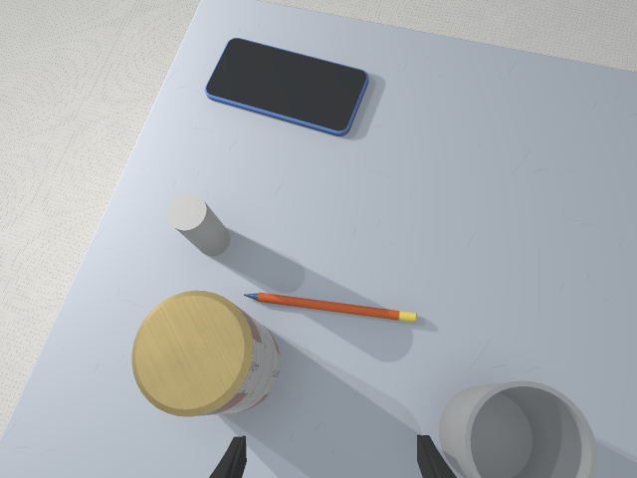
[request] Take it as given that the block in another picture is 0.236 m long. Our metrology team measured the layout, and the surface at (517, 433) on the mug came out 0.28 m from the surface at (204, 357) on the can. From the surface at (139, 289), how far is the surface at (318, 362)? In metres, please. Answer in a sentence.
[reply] It comes to 0.199 m.
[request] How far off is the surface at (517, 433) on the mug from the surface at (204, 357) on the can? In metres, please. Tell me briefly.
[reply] From what you told me, 0.28 m.
